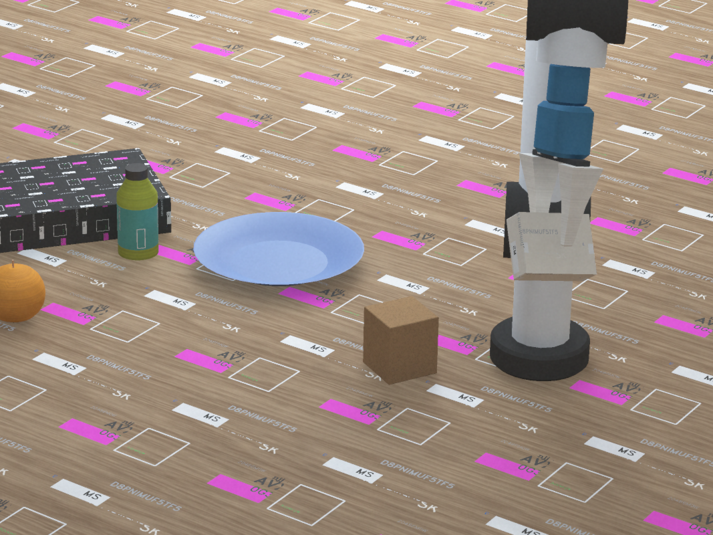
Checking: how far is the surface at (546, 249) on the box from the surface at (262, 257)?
0.8 meters
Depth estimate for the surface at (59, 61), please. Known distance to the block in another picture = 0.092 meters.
3.92 meters
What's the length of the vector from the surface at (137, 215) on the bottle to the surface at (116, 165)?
0.2 meters
